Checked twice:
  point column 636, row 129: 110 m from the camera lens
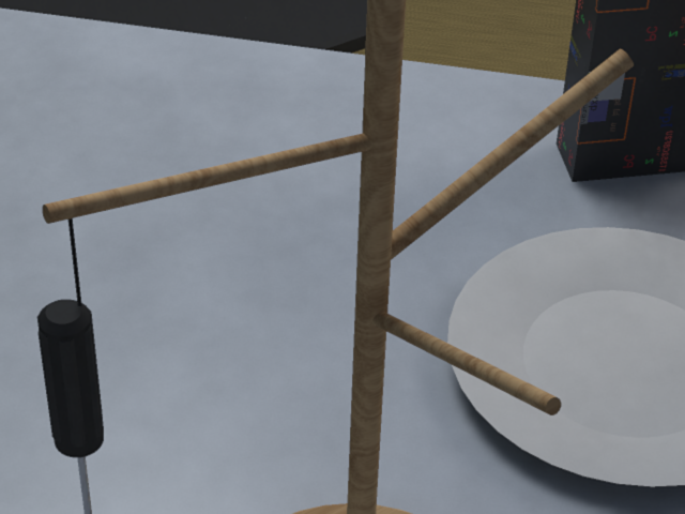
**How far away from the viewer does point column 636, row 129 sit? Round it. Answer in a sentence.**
About 106 centimeters, going by the photo. Is 110 m a typo?

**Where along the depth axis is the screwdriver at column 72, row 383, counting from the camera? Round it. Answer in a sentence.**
Its depth is about 59 centimeters.

